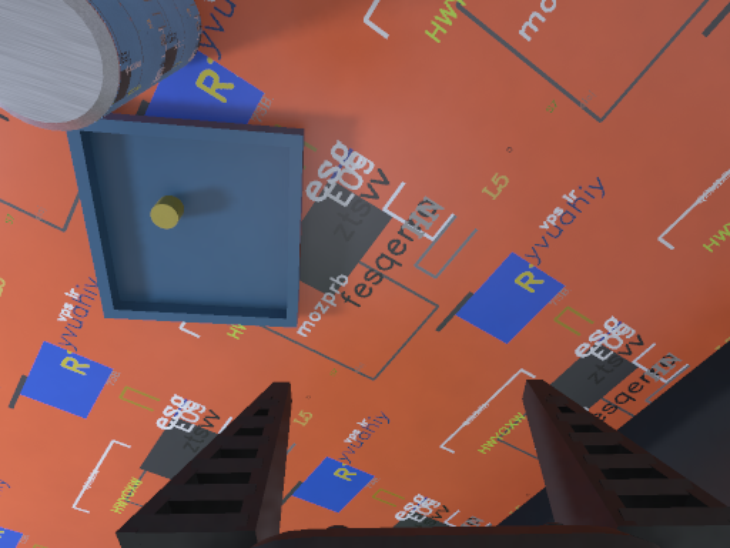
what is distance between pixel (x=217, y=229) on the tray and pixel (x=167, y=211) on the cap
3.6 cm
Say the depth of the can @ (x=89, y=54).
17.6 cm
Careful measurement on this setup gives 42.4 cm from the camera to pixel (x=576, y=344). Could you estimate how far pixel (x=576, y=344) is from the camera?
42.4 cm
